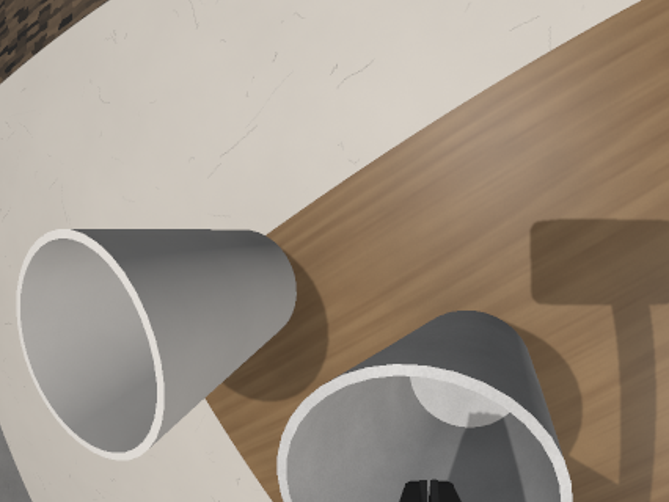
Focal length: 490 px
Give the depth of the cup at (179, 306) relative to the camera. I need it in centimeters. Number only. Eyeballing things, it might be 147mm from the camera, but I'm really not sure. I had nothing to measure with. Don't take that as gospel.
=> 14.6
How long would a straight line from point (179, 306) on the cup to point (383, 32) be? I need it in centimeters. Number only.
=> 14.5
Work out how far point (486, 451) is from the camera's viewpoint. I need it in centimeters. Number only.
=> 18.5
